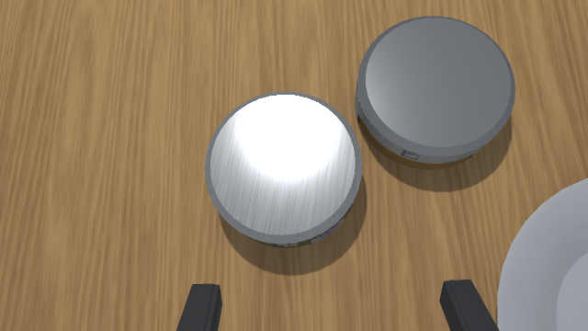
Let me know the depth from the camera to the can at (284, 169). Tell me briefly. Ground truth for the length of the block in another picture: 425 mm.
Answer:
The depth is 225 mm.
